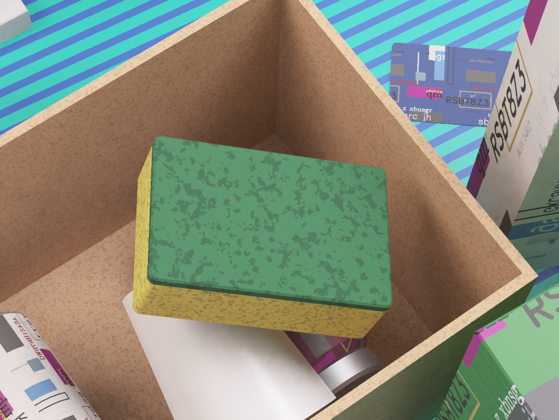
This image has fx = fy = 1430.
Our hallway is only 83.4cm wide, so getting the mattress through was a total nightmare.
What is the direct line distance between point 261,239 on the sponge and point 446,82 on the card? It comes to 27.5cm.
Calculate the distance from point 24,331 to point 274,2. ~21.3cm
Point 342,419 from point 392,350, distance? About 17.6cm.
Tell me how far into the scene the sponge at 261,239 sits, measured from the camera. I'd say 64.9cm.
